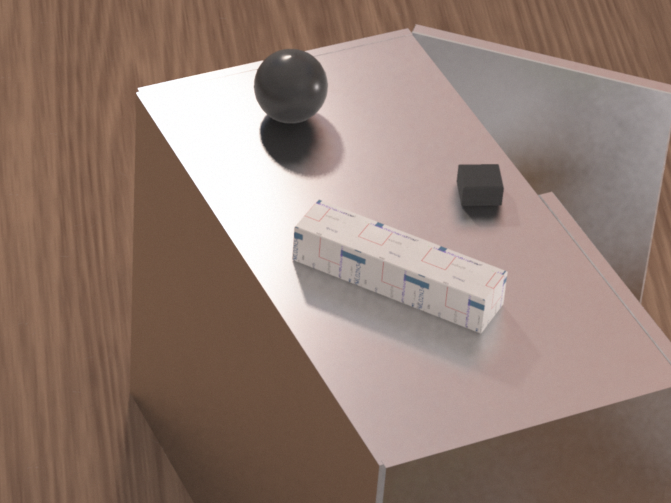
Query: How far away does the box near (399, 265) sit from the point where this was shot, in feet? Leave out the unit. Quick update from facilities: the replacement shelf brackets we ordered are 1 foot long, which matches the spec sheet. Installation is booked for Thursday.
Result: 7.9
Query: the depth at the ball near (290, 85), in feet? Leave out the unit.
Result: 8.4
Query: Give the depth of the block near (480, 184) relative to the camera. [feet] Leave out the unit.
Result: 8.3
